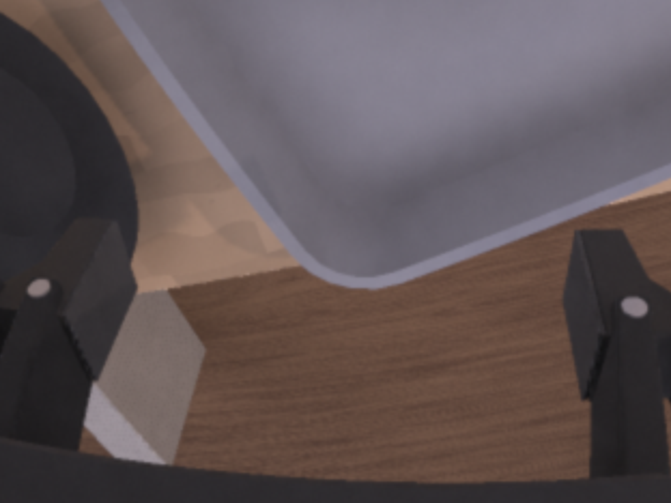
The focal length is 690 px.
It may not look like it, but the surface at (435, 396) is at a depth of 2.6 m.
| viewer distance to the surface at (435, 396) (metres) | 2.6 |
